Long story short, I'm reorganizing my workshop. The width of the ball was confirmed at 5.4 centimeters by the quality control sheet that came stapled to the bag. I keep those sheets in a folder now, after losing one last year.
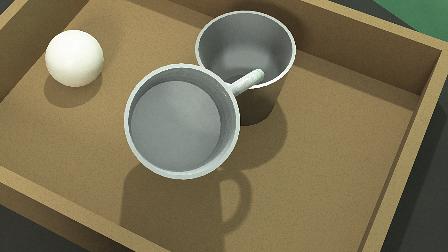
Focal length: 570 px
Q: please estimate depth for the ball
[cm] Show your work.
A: Actual size: about 5.4 cm (as stated)
Opposite edges: (45, 58), (103, 58)
Size in the image = 103 - 45 = 58 px
Distance = focal length * actual size / size in the image = 570 * 5.4 / 58 = 53.1 cm
